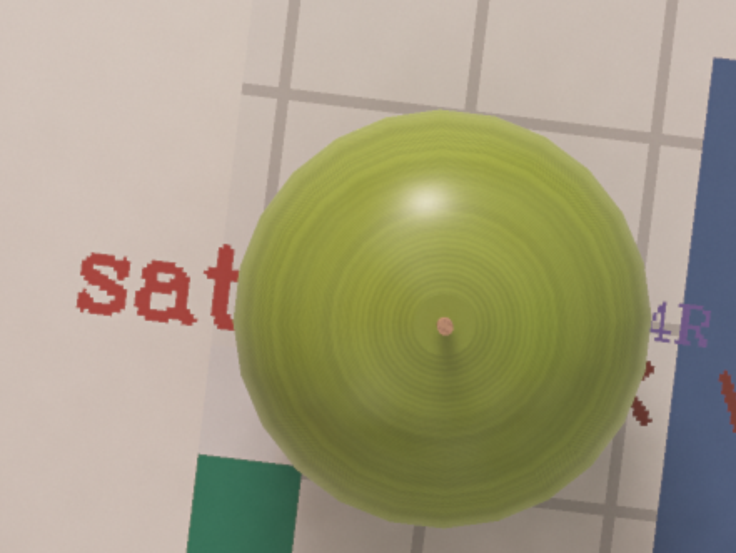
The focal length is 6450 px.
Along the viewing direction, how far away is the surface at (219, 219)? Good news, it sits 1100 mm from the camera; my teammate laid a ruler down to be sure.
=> 1100 mm
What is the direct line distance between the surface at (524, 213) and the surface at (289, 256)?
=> 39 mm
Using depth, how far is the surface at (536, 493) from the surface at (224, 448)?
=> 69 mm
